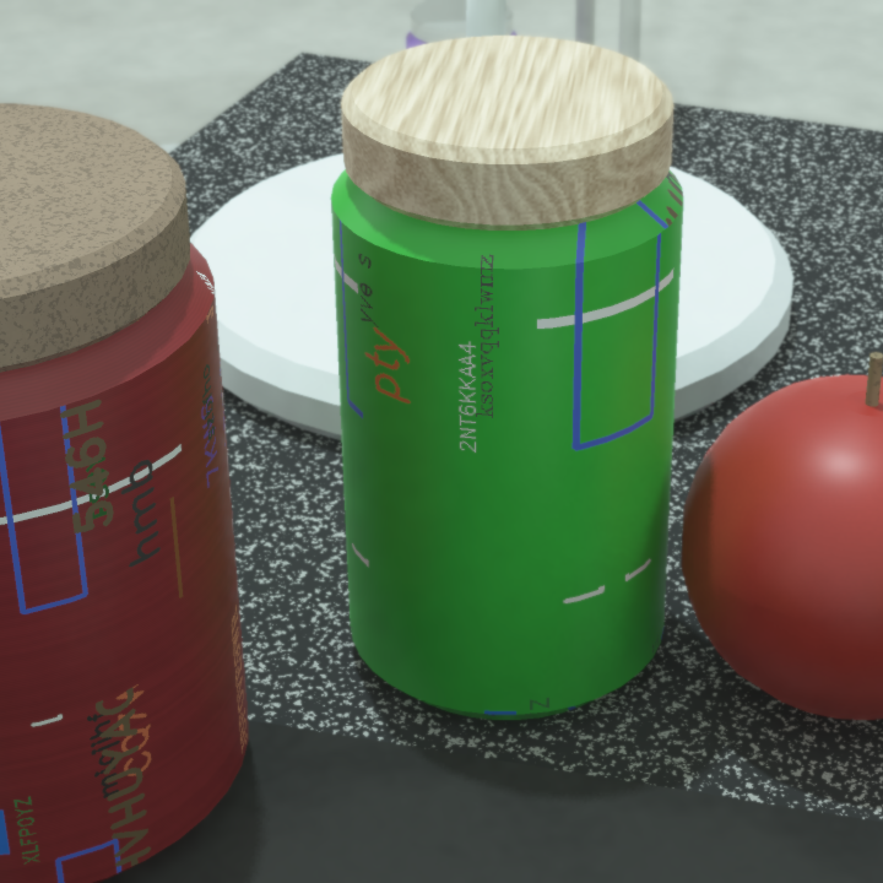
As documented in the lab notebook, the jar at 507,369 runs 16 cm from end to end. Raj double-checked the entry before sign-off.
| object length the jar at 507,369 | 16 cm |
